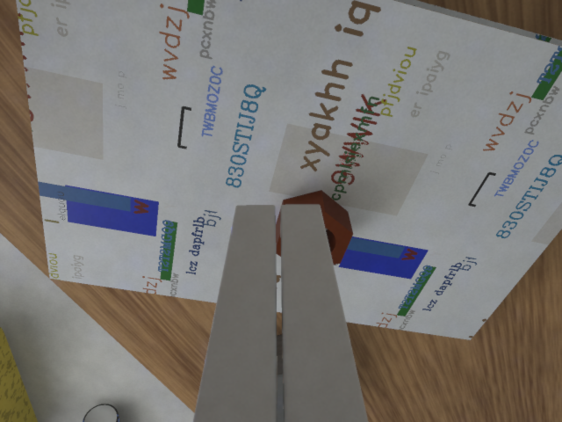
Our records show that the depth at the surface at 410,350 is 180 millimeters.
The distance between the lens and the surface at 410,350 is 180 millimeters.
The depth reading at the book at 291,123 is 105 millimeters.
